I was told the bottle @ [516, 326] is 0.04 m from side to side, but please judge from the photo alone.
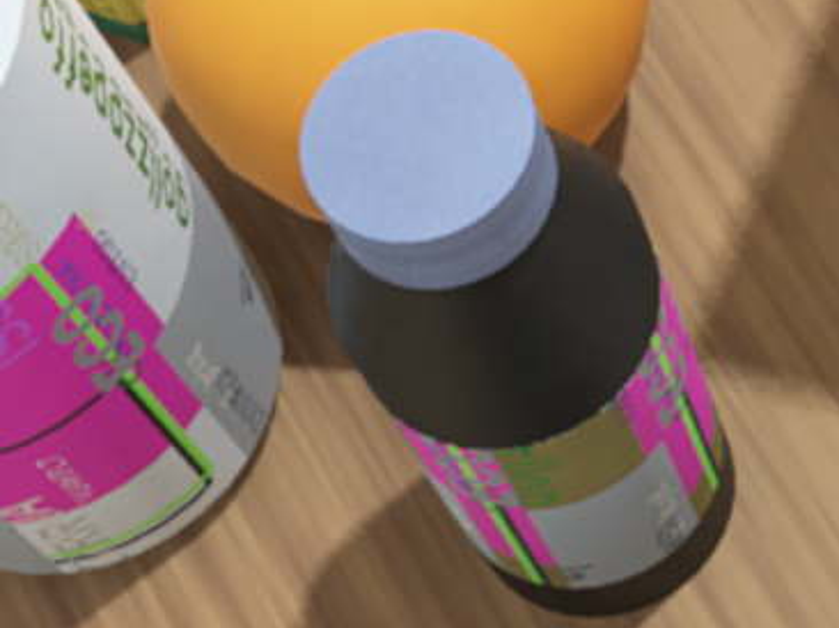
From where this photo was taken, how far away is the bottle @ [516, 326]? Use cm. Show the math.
Real size ≈ 4.3 cm
Opposite edges: (384, 408), (649, 236)
Size in pixels = sqrt((649 - 384)^2 + (408 - 236)^2) = 316 px
Focal length ≈ 2640 px
Distance from the camera = focal length * real size / size in pixels = 2640 * 4.3 / 316 = 35.9 cm
